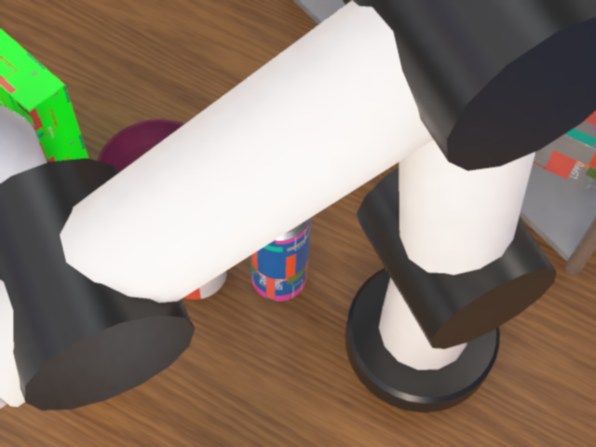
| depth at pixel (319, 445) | 0.843 metres |
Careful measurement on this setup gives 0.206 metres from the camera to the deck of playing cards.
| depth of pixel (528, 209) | 0.949 metres |
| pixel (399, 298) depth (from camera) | 0.755 metres |
